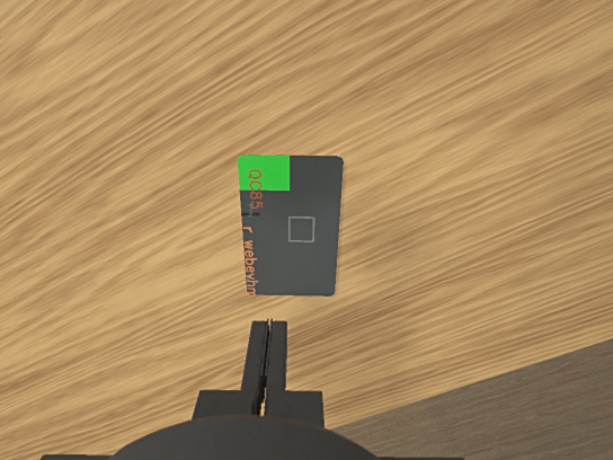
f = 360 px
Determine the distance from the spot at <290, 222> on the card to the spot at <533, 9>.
0.143 m
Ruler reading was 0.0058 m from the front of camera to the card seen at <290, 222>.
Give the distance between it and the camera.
0.0058 m can't be right. It looks like about 0.196 m.
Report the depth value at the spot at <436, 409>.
1.521 m
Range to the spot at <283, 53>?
0.162 m
